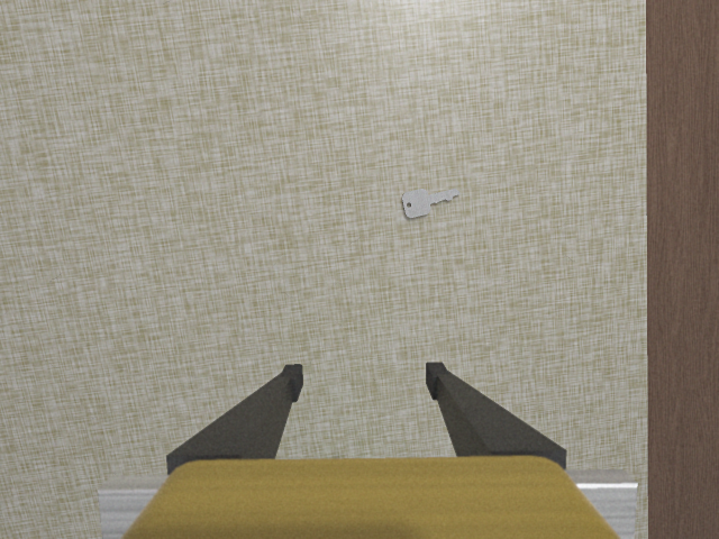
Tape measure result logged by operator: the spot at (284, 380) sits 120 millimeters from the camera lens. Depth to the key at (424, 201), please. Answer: around 244 millimeters
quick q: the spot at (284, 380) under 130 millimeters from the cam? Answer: yep
